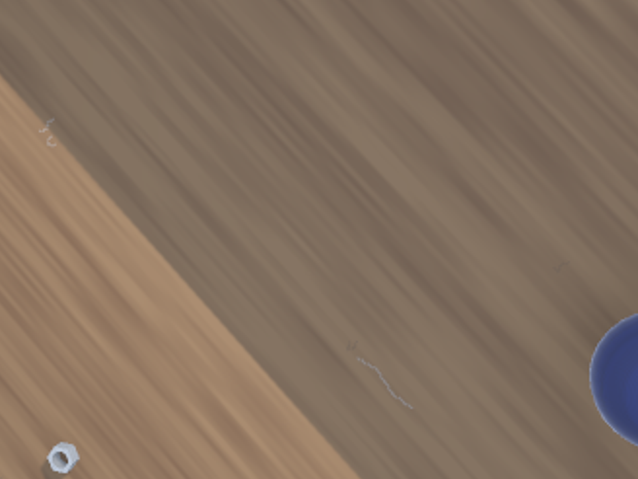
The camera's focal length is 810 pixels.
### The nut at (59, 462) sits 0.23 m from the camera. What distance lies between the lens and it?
0.23 m

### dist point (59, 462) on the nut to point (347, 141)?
0.12 m

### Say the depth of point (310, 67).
0.2 m

